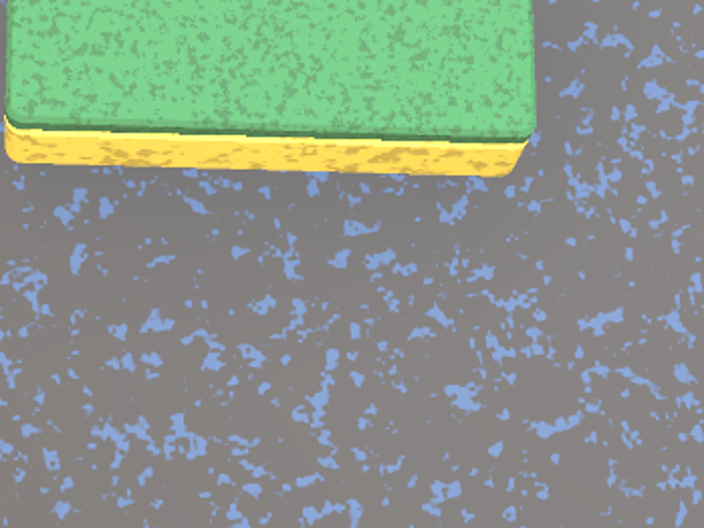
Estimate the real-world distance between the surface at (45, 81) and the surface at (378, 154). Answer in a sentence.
It comes to 0.065 m.
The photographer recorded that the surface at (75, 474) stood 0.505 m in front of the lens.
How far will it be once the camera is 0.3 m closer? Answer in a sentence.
It works out to 0.205 m.
